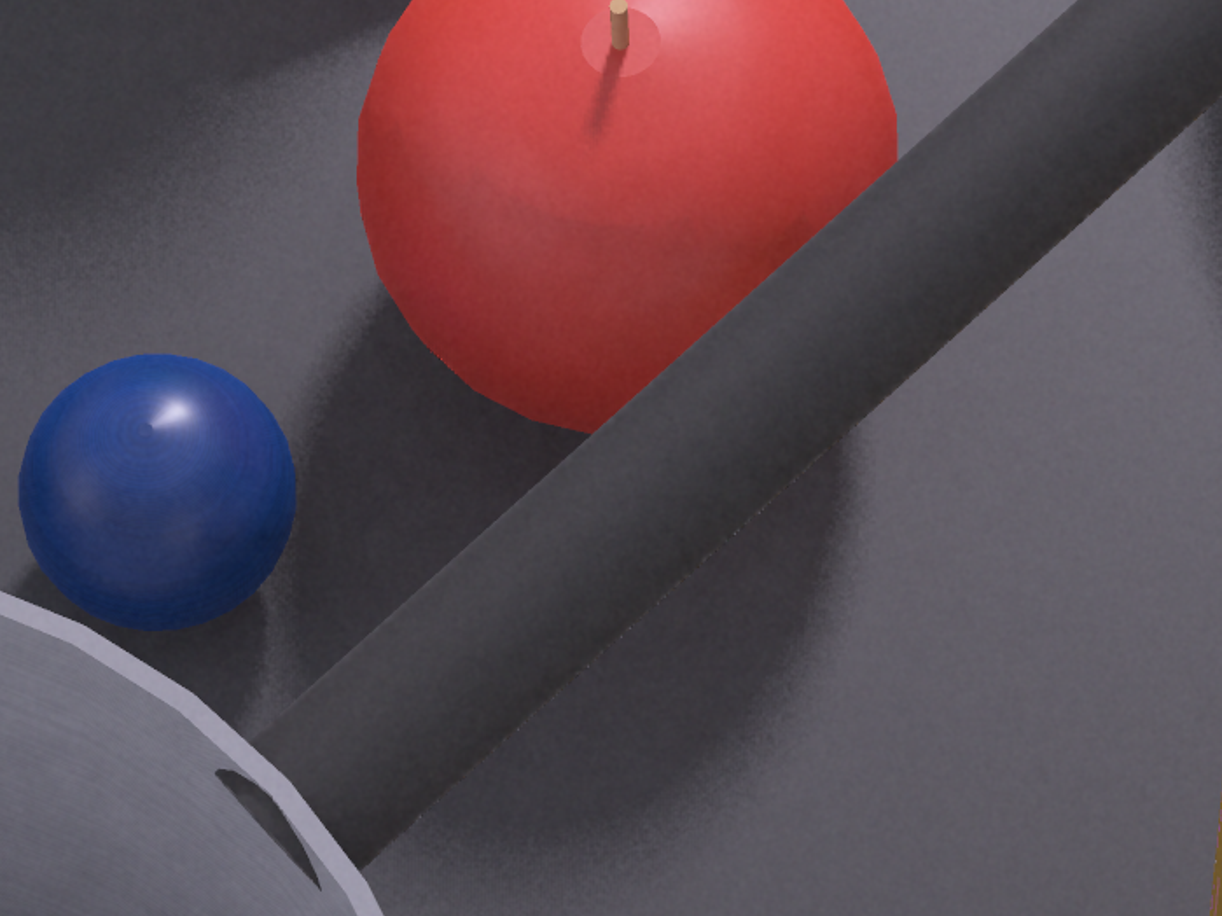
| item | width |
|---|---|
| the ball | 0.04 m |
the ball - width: 0.04 m.
